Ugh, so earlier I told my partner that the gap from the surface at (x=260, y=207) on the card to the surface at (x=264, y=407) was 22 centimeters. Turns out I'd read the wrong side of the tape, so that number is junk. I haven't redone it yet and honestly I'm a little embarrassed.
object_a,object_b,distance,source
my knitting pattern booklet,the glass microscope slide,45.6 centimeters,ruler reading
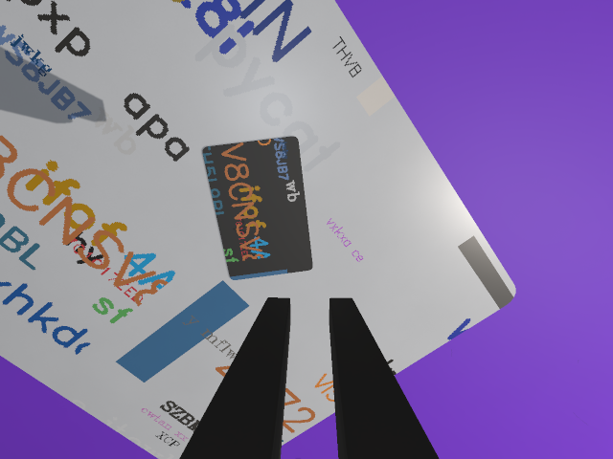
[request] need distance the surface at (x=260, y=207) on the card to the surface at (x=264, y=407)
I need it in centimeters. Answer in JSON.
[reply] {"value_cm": 16.2}
